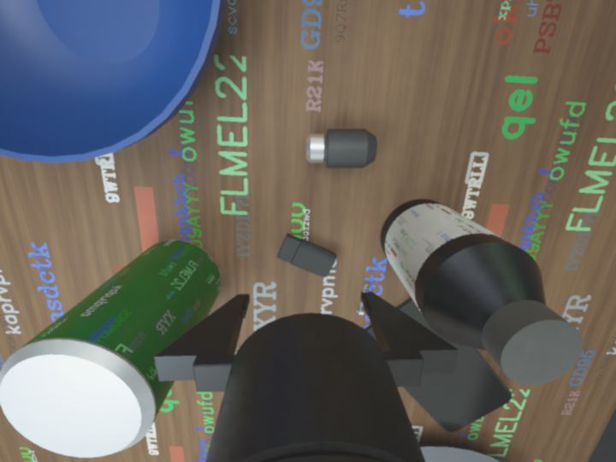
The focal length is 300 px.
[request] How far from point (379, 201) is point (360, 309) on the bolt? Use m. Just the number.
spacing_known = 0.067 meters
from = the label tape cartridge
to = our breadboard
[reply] 0.091
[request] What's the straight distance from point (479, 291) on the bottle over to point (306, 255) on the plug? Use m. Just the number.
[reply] 0.121
